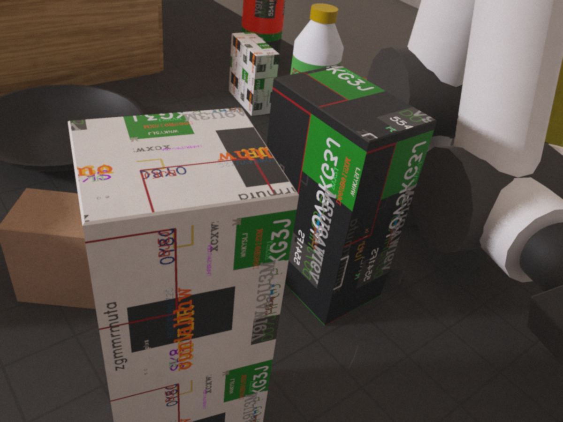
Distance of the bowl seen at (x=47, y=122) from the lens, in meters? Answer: 0.584 m
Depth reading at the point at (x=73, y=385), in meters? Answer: 0.34 m
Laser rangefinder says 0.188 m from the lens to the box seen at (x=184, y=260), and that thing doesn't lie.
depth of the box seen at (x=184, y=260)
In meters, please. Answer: 0.188 m
